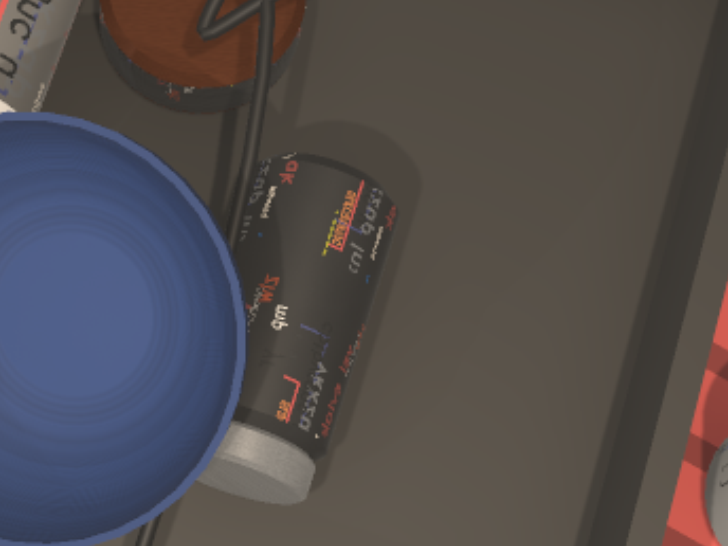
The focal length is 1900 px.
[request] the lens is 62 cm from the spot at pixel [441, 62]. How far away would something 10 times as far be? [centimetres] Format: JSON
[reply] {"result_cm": 620}
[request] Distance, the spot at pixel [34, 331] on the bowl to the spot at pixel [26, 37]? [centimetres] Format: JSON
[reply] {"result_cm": 9}
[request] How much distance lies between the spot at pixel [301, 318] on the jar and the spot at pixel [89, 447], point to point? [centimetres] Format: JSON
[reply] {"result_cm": 7}
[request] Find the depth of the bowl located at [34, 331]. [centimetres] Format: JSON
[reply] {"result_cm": 53.9}
